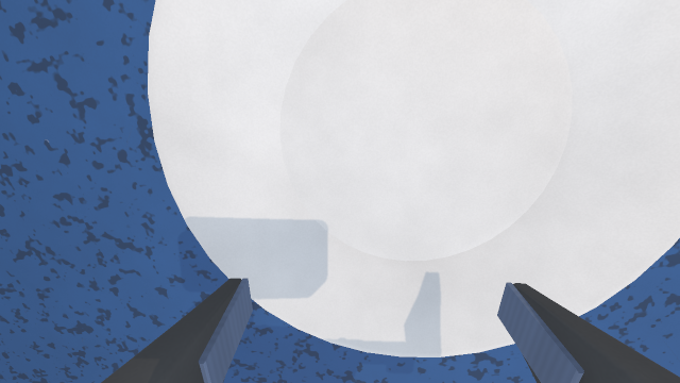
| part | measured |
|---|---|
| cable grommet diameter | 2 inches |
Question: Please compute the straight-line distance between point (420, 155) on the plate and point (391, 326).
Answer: That's roughly 3.5 inches.

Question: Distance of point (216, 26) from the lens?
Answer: Depth: 3.9 inches.

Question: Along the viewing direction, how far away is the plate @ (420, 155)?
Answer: About 4.8 inches from the camera.

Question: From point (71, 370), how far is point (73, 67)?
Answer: About 8.3 inches.

